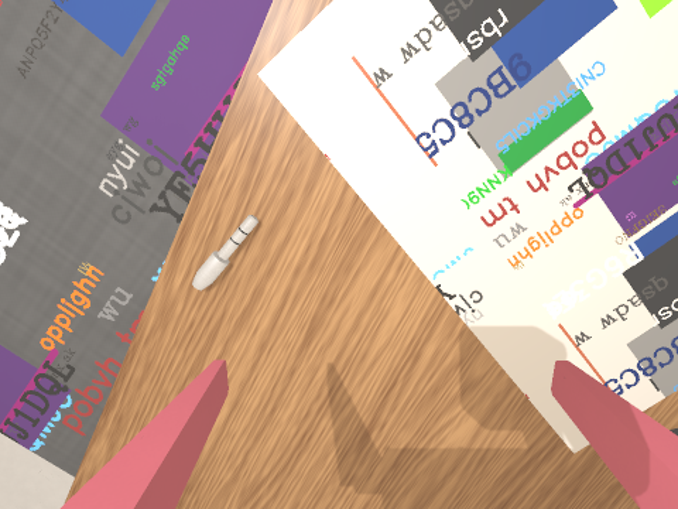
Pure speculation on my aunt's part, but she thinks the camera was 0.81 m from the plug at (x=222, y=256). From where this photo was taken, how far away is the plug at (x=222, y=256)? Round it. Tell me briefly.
0.22 m.

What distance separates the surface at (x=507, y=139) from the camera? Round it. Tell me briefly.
Around 0.2 m.

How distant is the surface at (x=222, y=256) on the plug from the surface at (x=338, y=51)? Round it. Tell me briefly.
~0.12 m

